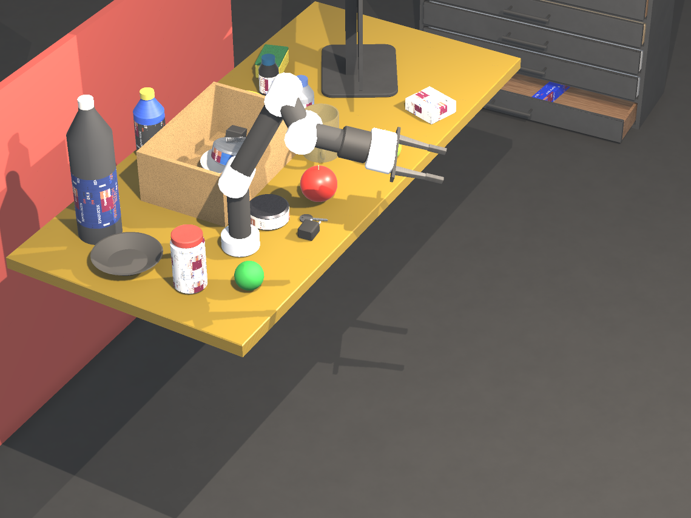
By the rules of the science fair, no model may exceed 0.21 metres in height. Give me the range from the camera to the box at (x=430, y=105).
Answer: 3.83 metres
